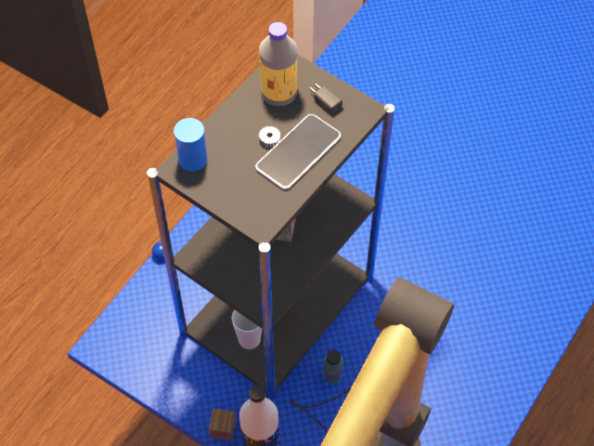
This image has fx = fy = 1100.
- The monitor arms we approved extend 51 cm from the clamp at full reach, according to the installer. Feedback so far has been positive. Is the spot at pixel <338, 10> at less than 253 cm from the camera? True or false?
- false
